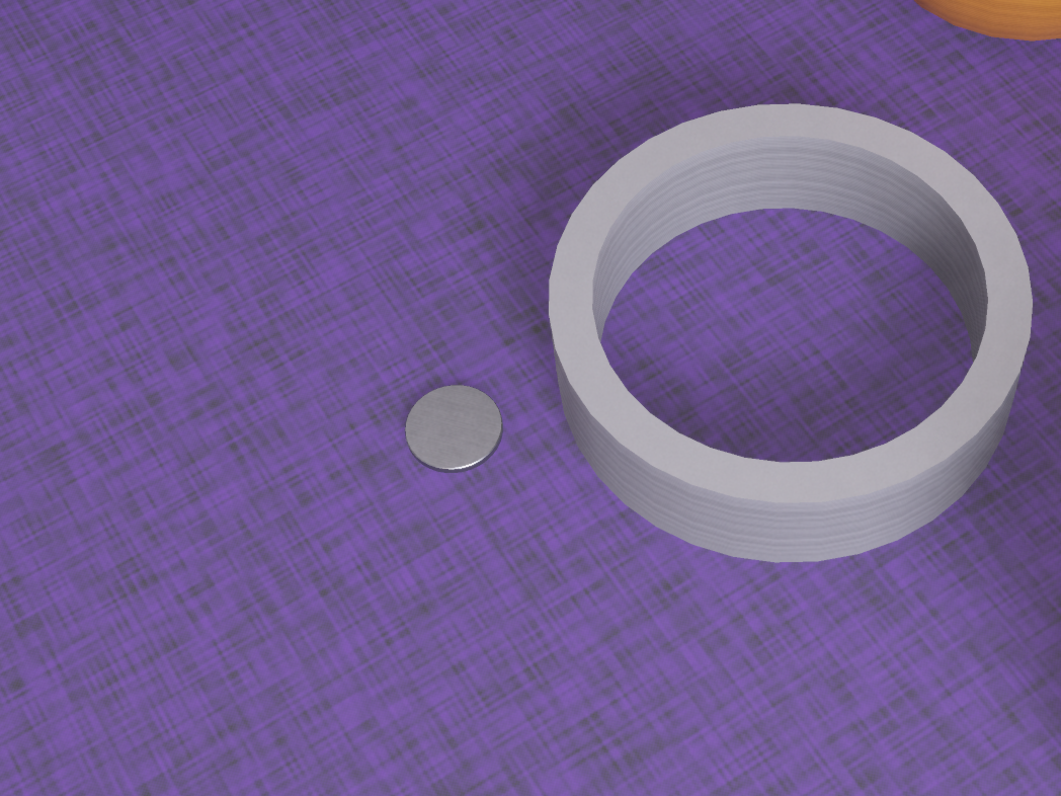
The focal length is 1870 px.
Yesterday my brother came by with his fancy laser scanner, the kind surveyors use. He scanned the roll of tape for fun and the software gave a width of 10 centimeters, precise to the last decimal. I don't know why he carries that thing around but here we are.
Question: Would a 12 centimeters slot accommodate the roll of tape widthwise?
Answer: yes

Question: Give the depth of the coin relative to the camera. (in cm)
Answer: about 41 centimeters

